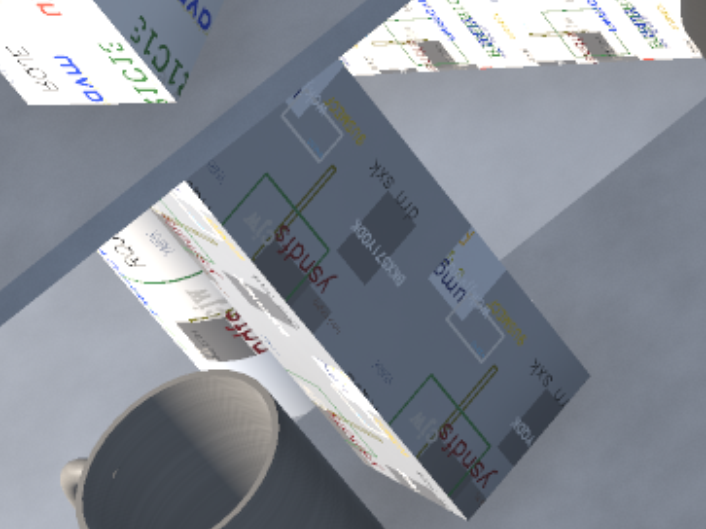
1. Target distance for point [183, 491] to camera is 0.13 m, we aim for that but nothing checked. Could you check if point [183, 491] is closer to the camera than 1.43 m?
No
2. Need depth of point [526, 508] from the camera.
The camera is separated from point [526, 508] by 2.52 m.
